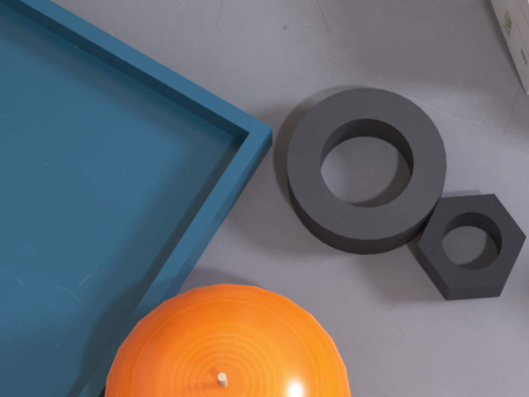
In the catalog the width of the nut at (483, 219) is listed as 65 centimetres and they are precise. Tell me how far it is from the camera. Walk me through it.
65 centimetres can't be right, so I'll go by the picture.
True span ~ 3.2 cm
Edge pixels: (426, 227), (512, 266)
Apparent span = sqrt((512 - 426)**2 + (266 - 227)**2) = 94 px
Focal length ~ 1870 px
Depth = focal length * true span / apparent span = 1870 * 3.2 / 94 = 63.7 cm
